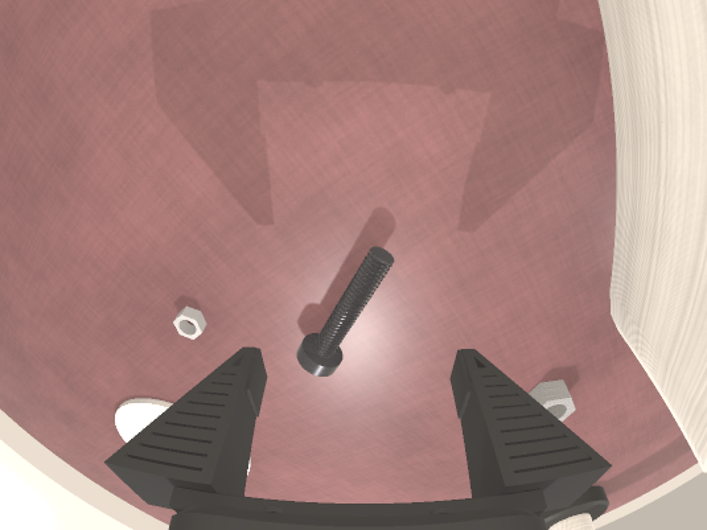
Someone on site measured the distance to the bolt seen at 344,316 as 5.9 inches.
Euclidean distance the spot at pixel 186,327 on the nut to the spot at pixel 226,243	2.1 inches
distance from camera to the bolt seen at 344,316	5.9 inches
